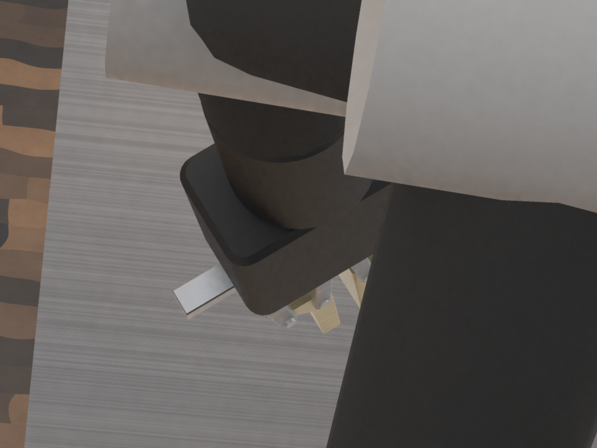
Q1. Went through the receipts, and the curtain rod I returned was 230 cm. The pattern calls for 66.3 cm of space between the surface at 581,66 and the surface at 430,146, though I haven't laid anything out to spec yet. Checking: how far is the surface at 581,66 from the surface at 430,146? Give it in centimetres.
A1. about 2.8 centimeters

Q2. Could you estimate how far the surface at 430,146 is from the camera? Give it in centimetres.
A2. about 32.6 centimeters

